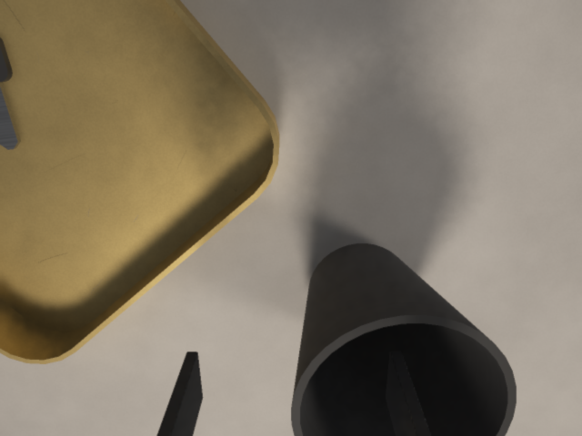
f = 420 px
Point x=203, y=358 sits 24 centimeters from the camera.
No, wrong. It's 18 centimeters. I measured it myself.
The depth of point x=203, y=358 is 18 centimeters.
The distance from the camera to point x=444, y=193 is 16 centimeters.
